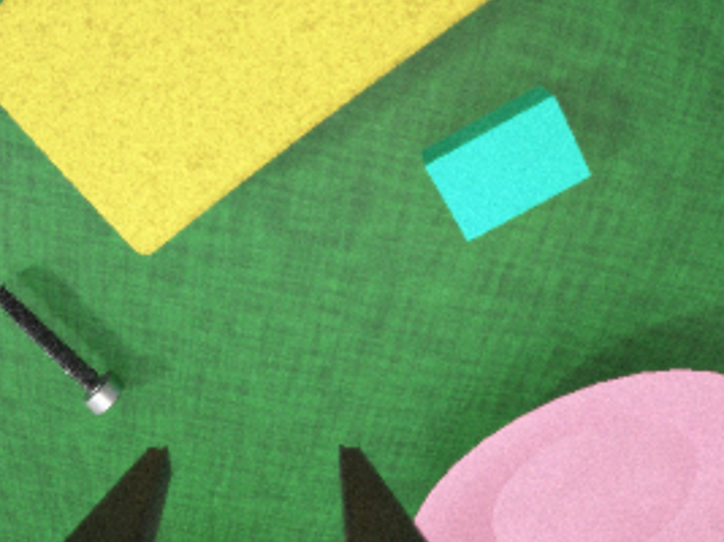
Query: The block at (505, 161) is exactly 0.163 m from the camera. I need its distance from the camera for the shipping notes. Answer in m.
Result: 0.163 m.
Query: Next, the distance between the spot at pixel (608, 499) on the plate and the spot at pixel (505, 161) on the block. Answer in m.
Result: 0.156 m.
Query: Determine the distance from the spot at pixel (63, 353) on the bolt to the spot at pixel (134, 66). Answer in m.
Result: 0.108 m.
